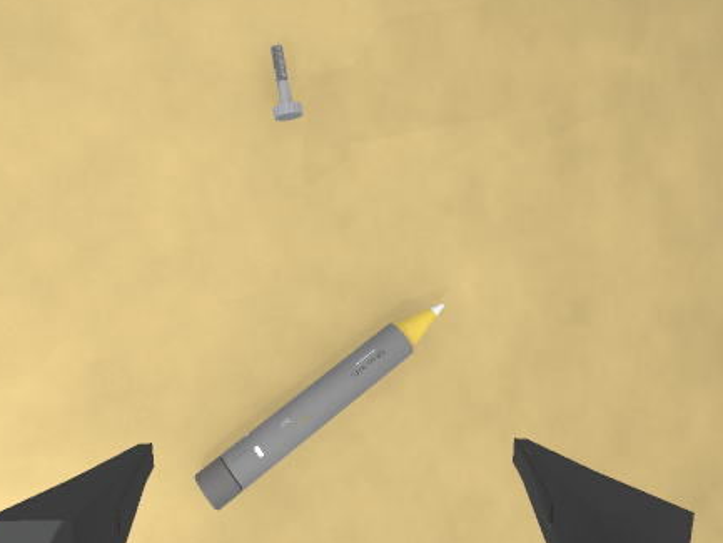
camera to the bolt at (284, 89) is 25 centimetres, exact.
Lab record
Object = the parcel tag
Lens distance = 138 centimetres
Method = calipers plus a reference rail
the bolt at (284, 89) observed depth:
25 centimetres
